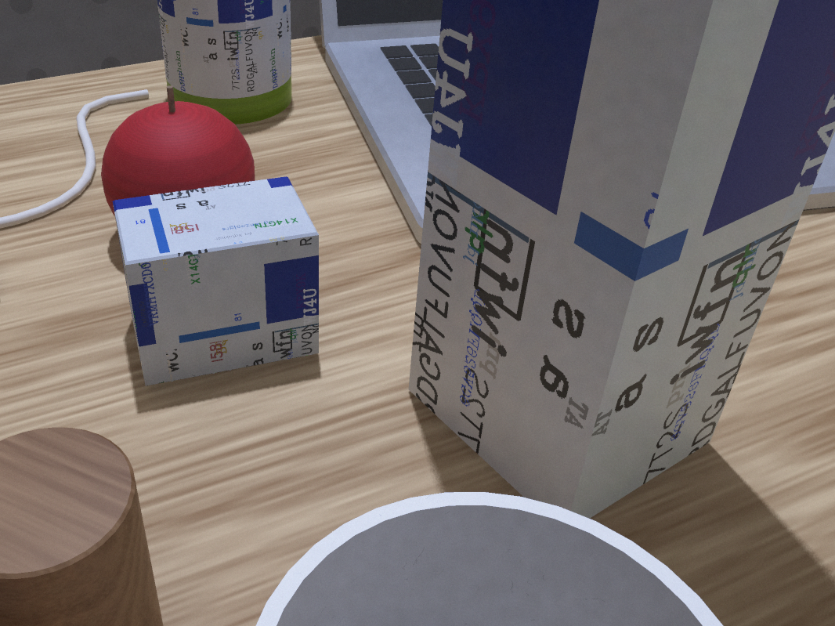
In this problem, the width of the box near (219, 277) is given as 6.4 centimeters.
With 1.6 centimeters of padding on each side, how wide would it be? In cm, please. 9.6 centimeters.
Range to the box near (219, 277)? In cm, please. ~28.6 centimeters.
